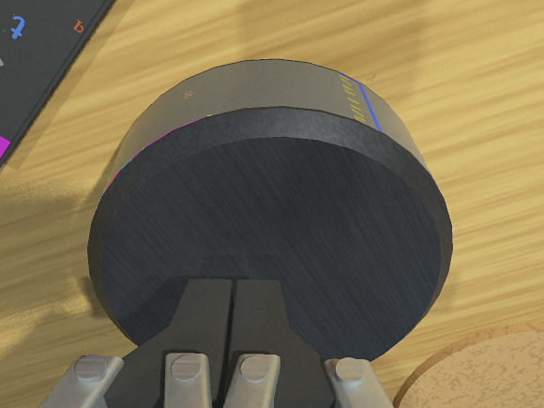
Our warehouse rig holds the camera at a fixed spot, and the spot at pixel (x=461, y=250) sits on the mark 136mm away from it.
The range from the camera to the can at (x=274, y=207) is 91mm.
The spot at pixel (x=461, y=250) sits 136mm from the camera.
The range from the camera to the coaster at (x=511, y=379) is 162mm.
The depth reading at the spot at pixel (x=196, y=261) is 97mm.
